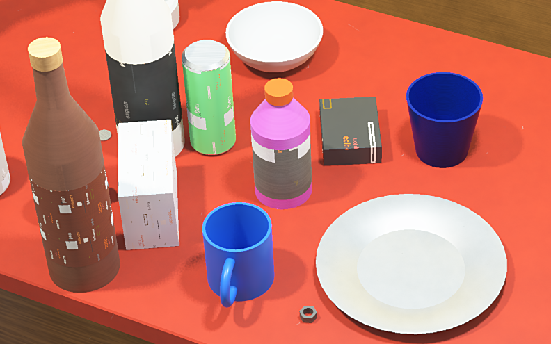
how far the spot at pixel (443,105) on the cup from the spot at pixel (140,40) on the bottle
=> Roughly 36 centimeters.
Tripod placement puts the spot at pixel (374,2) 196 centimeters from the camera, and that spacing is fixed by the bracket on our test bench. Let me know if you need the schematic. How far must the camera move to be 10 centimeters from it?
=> 186 centimeters.
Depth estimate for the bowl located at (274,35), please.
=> Roughly 181 centimeters.
